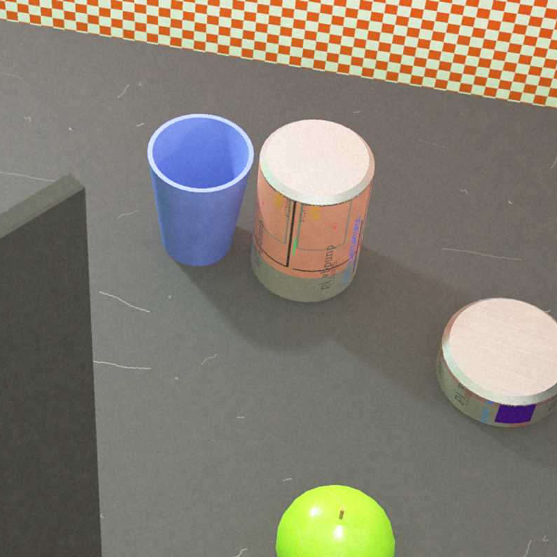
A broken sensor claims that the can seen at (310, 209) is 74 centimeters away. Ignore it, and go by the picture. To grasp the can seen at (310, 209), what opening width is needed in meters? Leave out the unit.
0.071
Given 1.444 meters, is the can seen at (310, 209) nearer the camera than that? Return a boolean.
true
